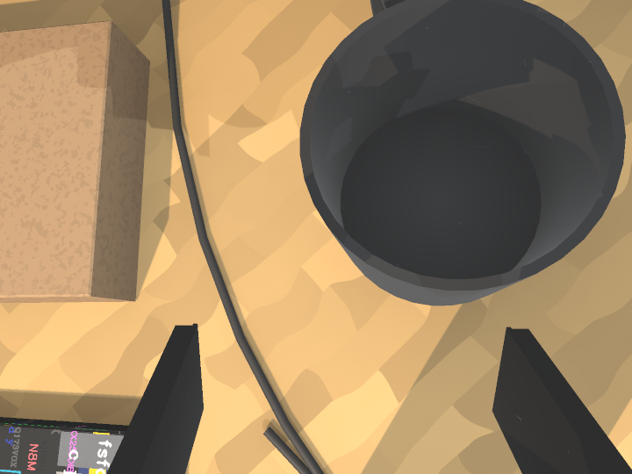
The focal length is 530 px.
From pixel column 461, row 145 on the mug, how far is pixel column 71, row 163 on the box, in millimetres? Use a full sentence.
Between pixel column 461, row 145 on the mug and pixel column 71, row 163 on the box, the distance is 159 mm.
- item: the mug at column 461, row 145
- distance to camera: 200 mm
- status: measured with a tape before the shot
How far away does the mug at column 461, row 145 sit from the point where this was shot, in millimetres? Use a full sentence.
Seen from the camera, the mug at column 461, row 145 lies at a depth of 200 mm.
